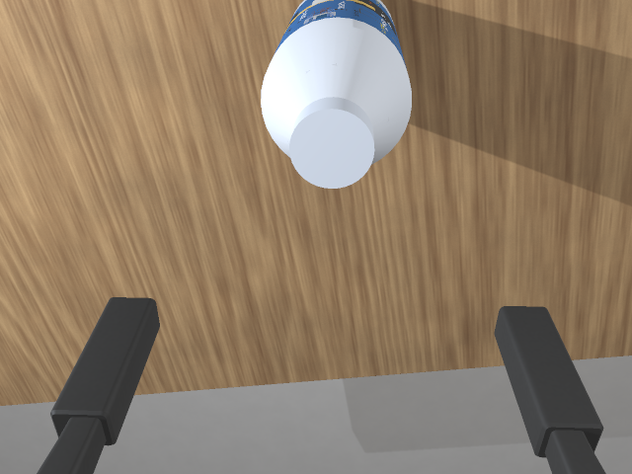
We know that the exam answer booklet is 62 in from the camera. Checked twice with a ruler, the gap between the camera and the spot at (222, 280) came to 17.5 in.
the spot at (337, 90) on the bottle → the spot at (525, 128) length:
7.8 in.
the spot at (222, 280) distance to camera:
17.5 in.
